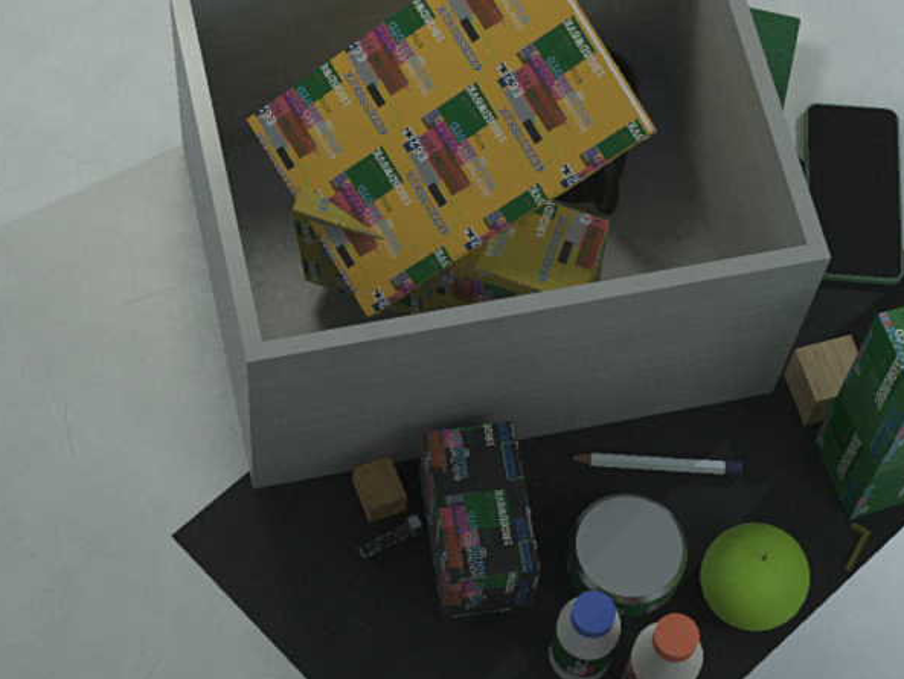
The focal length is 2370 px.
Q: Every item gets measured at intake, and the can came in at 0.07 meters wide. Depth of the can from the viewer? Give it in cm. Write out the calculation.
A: Real size ≈ 7.0 cm, as given
Edge pixels: (574, 526), (679, 579)
Size in pixels = sqrt((679 - 574)^2 + (579 - 526)^2) = 118 px
Distance from the camera = focal length * real size / size in pixels = 2370 * 7.0 / 118 = 140.6 cm
